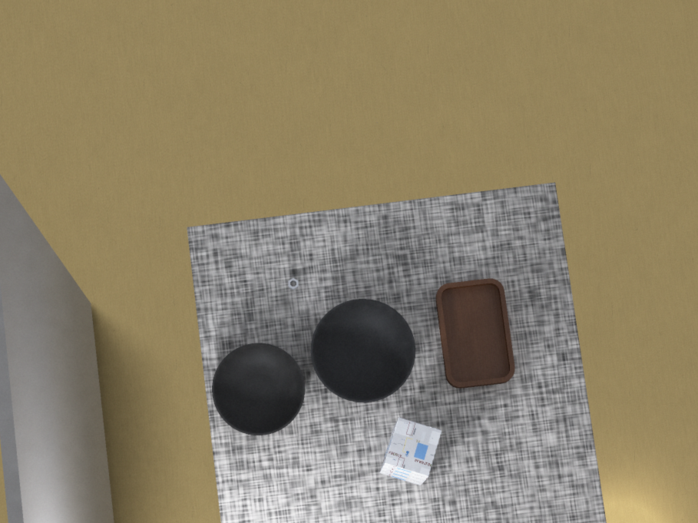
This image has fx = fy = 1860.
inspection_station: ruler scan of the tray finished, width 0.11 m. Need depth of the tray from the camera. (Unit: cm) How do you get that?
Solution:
True span: about 11.0 cm, as given
Opposite edges: (441, 337), (509, 328)
Apparent span = sqrt((509 - 441)^2 + (337 - 328)^2) = 69 px
Distance = focal length * true span / apparent span = 1860 * 11.0 / 69 = 296.5 cm
